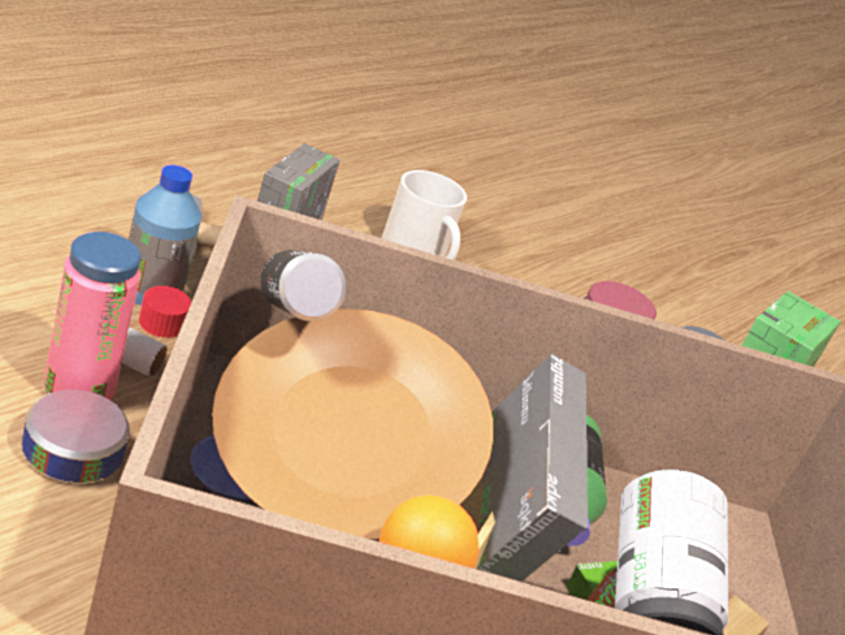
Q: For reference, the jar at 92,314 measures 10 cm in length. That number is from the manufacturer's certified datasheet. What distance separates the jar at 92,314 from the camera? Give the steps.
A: Physical span = 10.0 cm (from the question)
Endpoints: (81, 390), (108, 233)
Span in the image = √((108 - 81)² + (390 - 233)²) = 159 px
Focal length ≈ 1270 px
Distance from the camera = focal length · physical span / span in the image = 1270 · 10.0 / 159 = 79.9 cm
